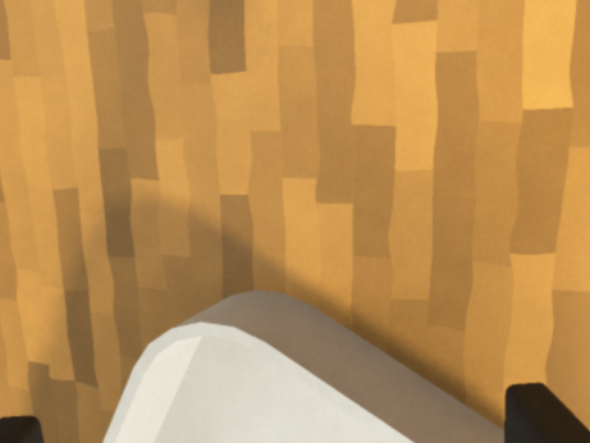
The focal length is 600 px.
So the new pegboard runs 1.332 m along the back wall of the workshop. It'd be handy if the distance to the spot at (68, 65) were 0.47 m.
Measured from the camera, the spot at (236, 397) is 0.233 m away.
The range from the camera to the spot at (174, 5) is 0.219 m.
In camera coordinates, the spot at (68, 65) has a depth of 0.242 m.
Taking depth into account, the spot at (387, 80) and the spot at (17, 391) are 0.225 m apart.
